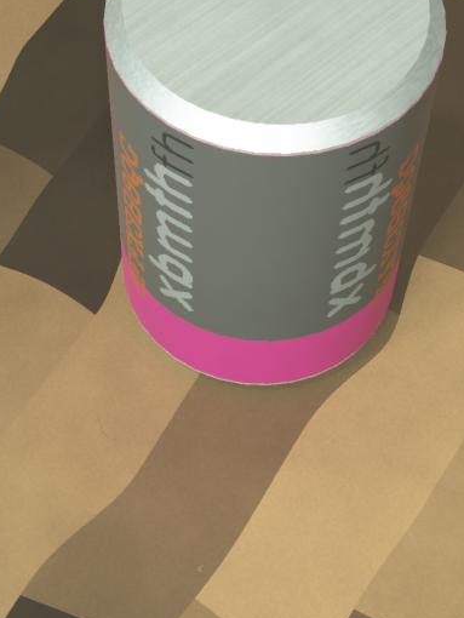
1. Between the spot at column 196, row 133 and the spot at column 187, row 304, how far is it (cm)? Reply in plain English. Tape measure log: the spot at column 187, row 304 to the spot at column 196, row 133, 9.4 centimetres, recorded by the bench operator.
In the real scene, the spot at column 187, row 304 and the spot at column 196, row 133 are separated by 9.4 centimetres, point to point.
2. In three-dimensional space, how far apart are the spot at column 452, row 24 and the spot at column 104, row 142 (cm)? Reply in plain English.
A straight line from the spot at column 452, row 24 to the spot at column 104, row 142 would be 15.4 centimetres long.
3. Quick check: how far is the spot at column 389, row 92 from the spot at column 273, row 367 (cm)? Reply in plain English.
Measured point to point, the spot at column 389, row 92 and the spot at column 273, row 367 are 13.2 centimetres apart.
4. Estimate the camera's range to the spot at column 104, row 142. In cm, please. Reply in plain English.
The z-distance from the camera to the spot at column 104, row 142 is 57.4 centimetres.
